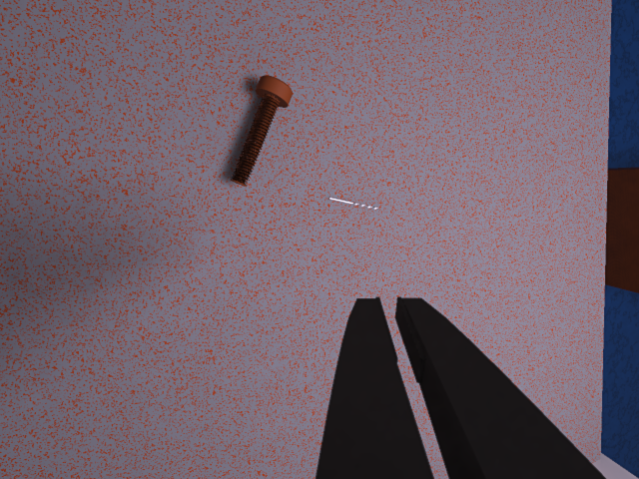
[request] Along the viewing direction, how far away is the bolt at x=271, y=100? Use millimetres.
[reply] 281 millimeters.
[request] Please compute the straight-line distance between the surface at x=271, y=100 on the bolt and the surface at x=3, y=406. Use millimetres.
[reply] 340 millimeters.
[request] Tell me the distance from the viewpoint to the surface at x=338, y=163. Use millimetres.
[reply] 331 millimeters.
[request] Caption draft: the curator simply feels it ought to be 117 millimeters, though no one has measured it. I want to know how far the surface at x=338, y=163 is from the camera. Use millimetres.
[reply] 331 millimeters.
